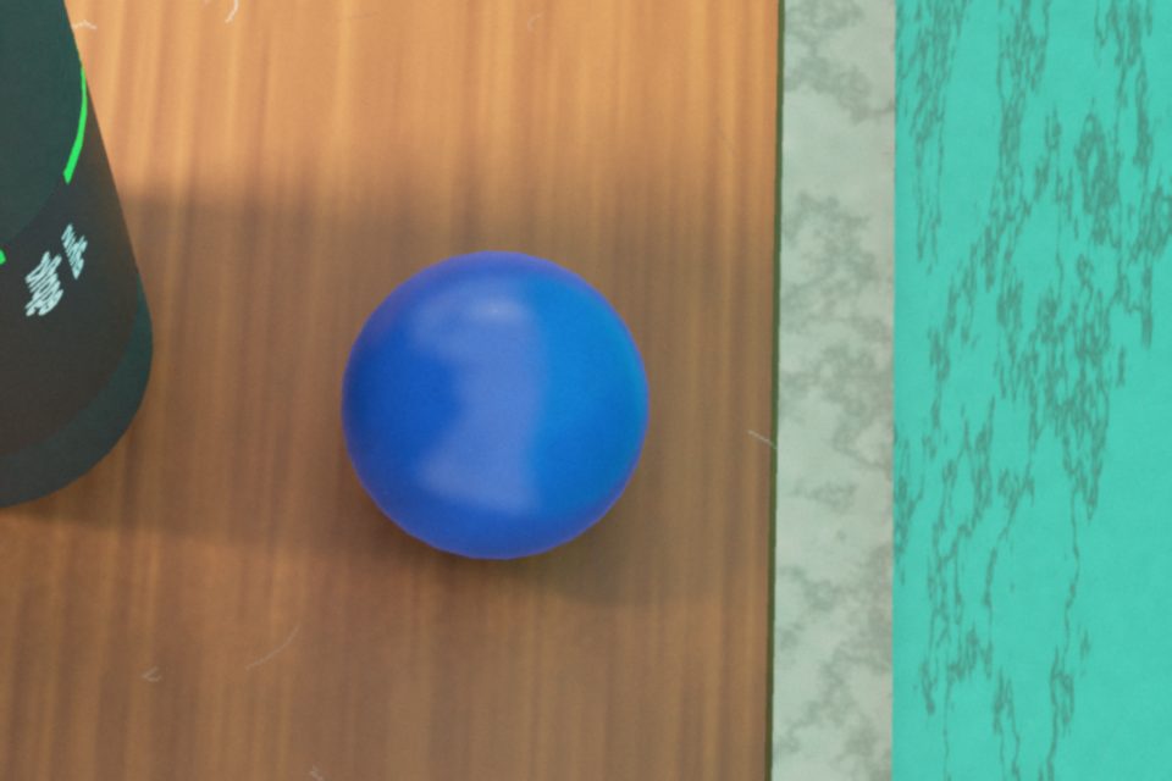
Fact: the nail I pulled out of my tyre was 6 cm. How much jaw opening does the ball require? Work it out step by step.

Distance ≈ 60.3 cm
Endpoints: (342, 405), (647, 405)
Size in pixels = 647 − 342 = 305 px
Focal length ≈ 2840 px
True size = distance × size in pixels ÷ focal length = 60.3 × 305 ÷ 2840 = 6.5 cm
